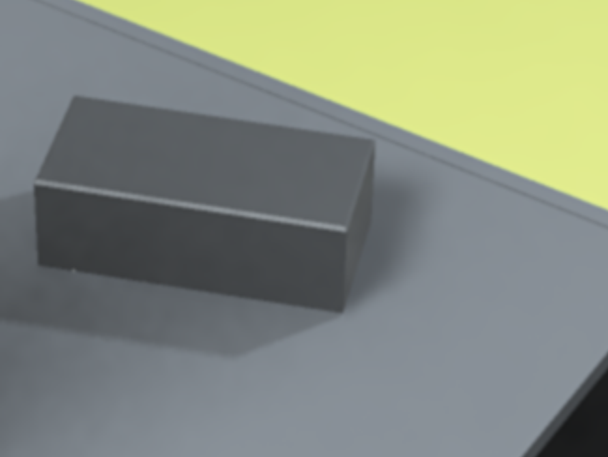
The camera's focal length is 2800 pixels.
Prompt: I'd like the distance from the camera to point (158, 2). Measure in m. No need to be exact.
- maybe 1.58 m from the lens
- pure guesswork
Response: 1.79 m

